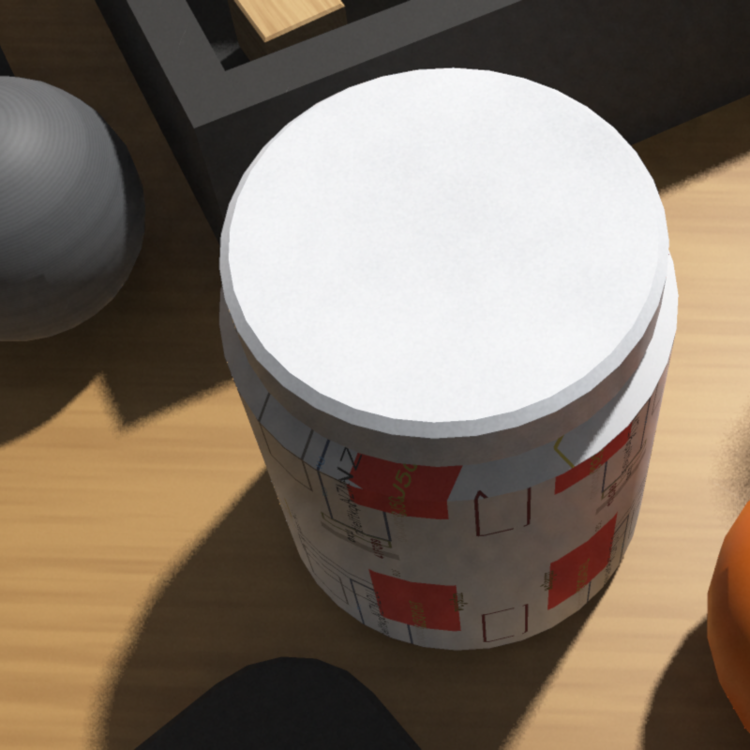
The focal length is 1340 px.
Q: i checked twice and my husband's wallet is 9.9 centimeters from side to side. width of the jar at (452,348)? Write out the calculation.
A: Depth ≈ 25.1 cm
Edges: (226, 359), (669, 359)
Span in pixels = 669 − 226 = 443 px
Actual span = depth × span in pixels / focal length = 25.1 × 443 / 1340 = 8.3 cm
